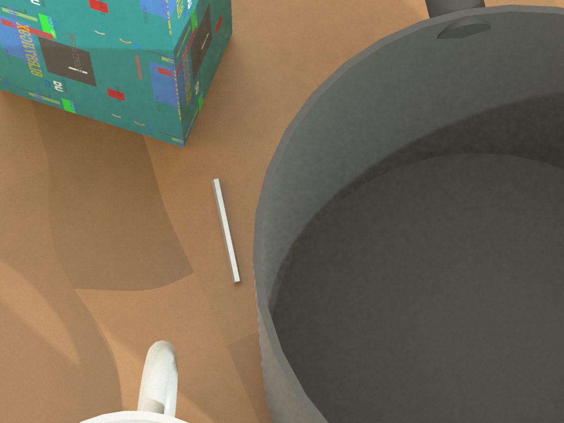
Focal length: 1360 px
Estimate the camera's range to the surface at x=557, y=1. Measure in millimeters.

648 millimetres

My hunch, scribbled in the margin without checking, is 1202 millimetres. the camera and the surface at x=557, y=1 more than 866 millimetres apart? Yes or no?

no

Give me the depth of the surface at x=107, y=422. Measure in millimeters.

482 millimetres

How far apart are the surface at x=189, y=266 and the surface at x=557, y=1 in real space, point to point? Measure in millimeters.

219 millimetres

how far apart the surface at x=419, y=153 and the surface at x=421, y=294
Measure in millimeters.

64 millimetres

